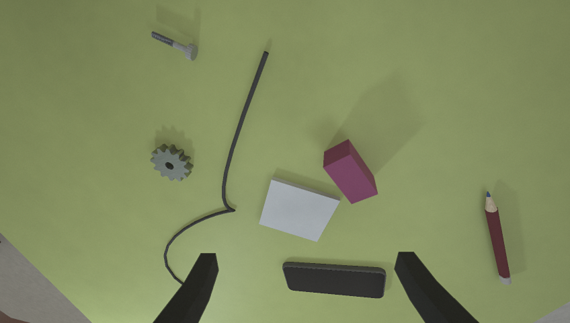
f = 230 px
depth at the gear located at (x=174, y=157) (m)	0.241
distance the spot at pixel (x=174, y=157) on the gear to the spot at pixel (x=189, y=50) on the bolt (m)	0.114
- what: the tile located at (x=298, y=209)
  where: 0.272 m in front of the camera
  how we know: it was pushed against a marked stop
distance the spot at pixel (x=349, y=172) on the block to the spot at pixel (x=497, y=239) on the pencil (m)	0.185
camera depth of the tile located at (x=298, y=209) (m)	0.272
